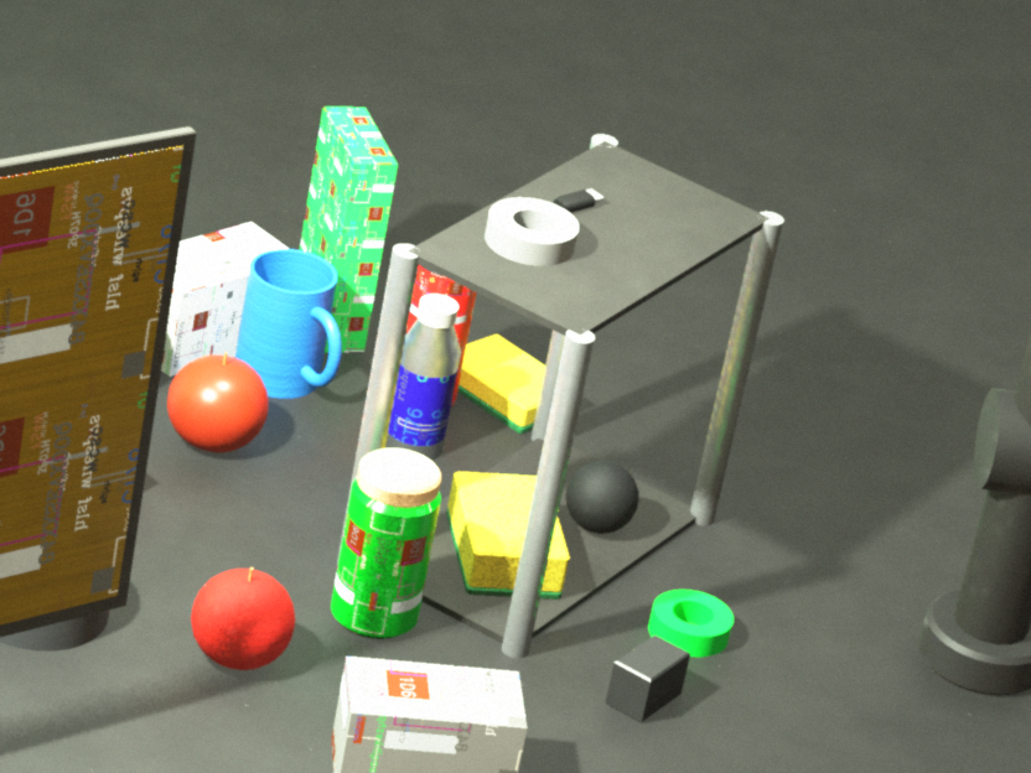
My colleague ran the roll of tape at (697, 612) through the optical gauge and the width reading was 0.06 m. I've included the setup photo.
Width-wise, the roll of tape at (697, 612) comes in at 0.06 m.
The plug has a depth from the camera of 3.22 m.
